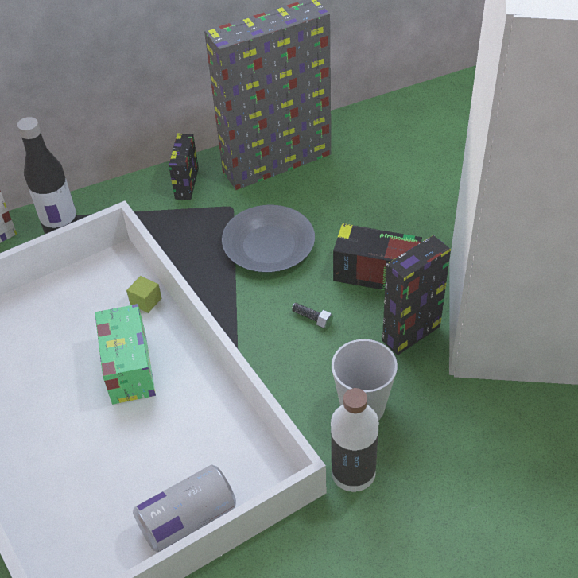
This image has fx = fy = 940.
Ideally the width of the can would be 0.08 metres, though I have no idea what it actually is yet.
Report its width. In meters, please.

0.06

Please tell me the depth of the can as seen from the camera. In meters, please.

1.21

